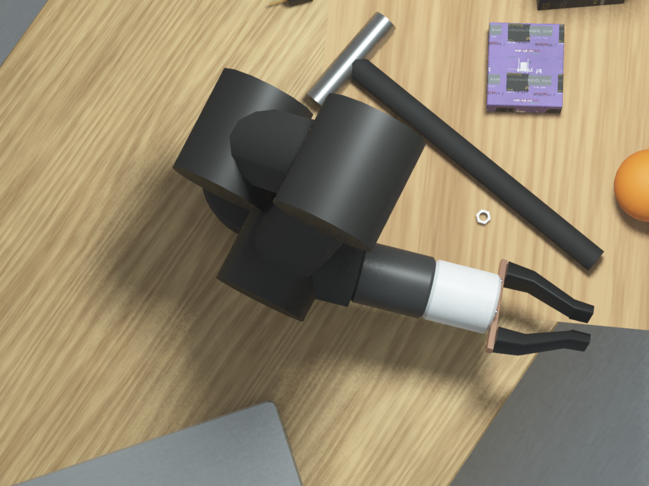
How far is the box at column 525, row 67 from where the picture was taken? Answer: 5.5 ft
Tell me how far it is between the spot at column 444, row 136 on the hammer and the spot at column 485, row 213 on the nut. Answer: 0.3 ft
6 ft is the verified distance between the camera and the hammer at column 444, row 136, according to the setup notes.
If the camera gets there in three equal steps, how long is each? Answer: 2 ft
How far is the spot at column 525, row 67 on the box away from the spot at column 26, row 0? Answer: 4 ft
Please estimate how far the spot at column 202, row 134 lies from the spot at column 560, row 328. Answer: 3.9 ft
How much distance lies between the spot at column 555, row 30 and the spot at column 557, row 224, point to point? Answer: 0.7 ft
